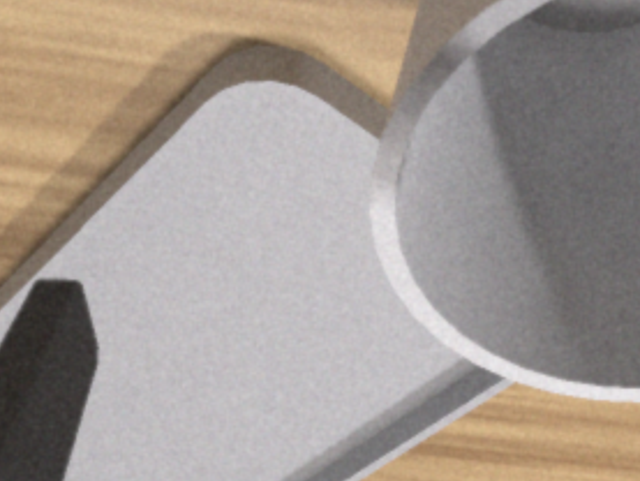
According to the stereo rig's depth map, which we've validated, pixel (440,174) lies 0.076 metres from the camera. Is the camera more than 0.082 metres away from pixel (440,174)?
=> nope
